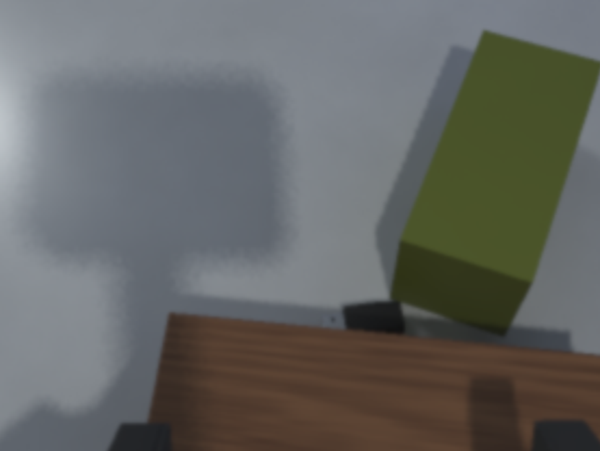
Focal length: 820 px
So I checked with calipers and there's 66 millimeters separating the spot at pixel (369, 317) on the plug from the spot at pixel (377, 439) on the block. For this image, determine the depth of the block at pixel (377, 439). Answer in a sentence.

The camera is 188 millimeters from the block at pixel (377, 439).

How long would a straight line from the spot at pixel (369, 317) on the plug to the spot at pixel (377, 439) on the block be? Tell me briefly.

According to the information above, 66 millimeters.

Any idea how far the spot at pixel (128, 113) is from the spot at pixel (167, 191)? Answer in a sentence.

I get 37 millimeters.

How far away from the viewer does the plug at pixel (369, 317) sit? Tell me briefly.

250 millimeters.

